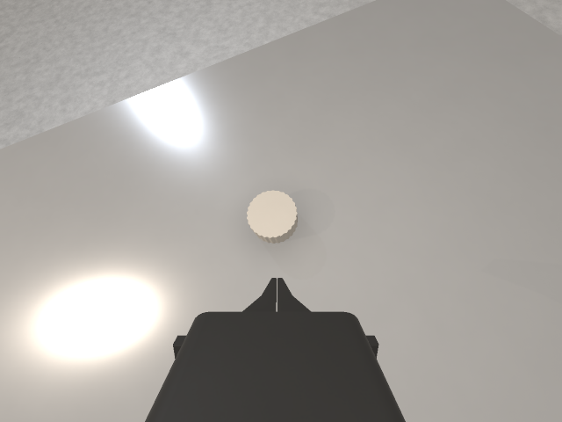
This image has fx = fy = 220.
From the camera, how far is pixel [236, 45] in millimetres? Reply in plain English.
Close to 1618 millimetres.
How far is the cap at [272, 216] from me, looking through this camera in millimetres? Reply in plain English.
Looks like 255 millimetres.
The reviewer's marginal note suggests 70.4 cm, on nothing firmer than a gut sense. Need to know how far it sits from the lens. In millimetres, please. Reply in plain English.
Approximately 255 millimetres.
